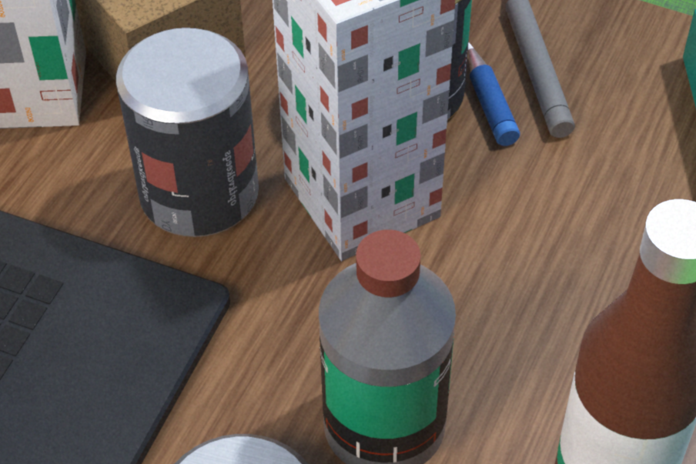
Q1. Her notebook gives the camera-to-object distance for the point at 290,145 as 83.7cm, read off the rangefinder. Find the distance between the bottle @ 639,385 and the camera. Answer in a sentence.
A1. The distance between the lens and the bottle @ 639,385 is 60.7cm.

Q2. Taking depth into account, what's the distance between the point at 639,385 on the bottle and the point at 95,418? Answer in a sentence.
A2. The direct distance between the point at 639,385 on the bottle and the point at 95,418 works out to 30.6cm.

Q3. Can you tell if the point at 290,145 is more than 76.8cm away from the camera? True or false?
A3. true

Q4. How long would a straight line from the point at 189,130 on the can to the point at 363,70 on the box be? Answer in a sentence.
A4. Going straight from the point at 189,130 on the can to the point at 363,70 on the box covers 11.1cm.

